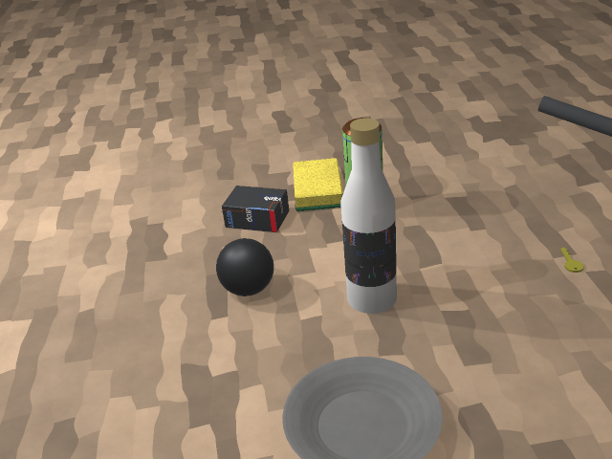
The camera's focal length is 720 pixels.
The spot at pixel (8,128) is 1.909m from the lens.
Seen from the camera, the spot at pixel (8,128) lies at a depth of 1.909m.
